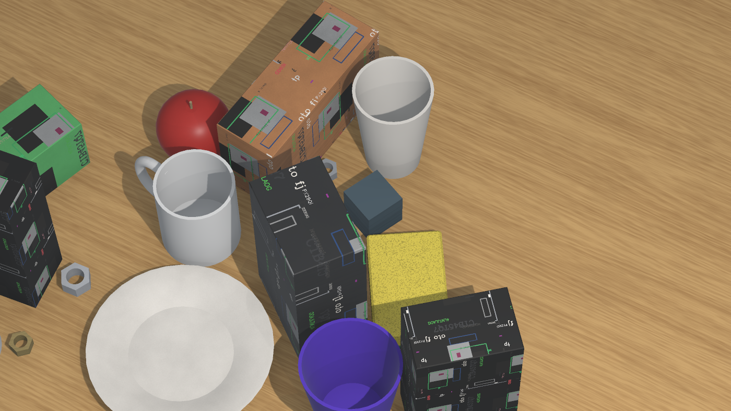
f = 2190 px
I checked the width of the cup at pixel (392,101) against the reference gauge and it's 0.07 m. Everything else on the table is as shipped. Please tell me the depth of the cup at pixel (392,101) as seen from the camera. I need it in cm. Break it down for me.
Actual size ~ 7.0 cm, as given
Endpoints: (355, 109), (427, 124)
Size in pixels = sqrt((427 - 355)**2 + (124 - 109)**2) = 74 px
Depth = focal length * actual size / size in pixels = 2190 * 7.0 / 74 = 207.2 cm
